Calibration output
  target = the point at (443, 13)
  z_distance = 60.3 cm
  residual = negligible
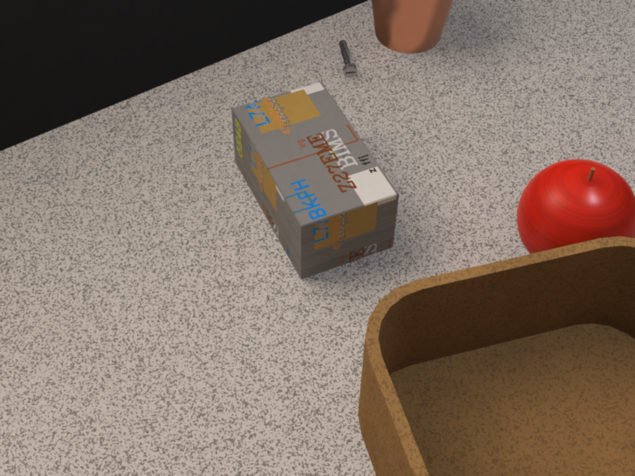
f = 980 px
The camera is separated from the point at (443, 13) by 60.3 cm.
